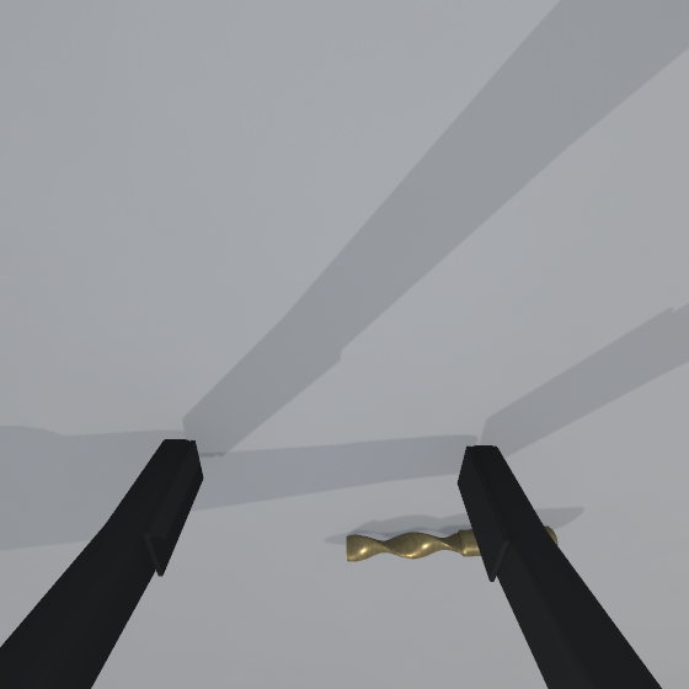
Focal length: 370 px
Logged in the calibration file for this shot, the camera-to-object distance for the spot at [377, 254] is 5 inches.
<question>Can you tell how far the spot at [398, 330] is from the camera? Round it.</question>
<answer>That's 6 inches.</answer>
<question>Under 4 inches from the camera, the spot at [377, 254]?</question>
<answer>No</answer>
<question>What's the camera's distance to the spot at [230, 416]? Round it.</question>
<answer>The camera is 6 inches from the spot at [230, 416].</answer>
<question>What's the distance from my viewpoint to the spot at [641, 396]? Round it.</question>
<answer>6 inches.</answer>
